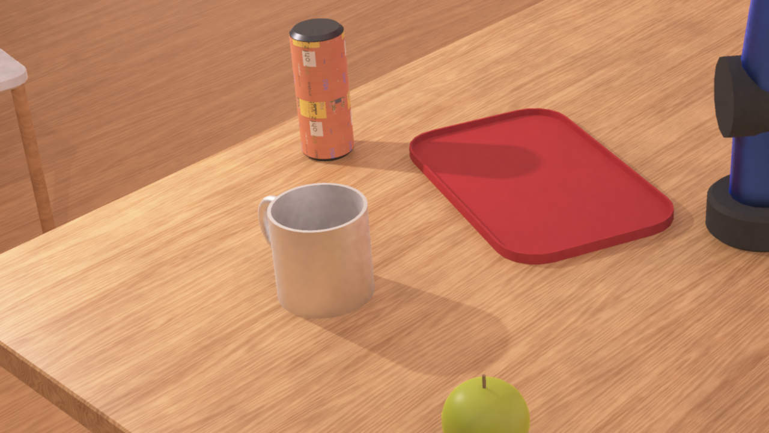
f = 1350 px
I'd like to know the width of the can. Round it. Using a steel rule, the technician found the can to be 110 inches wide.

Roughly 2 inches. The 110 inches figure must have the wrong number or unit.

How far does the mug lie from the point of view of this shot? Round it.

about 42 inches

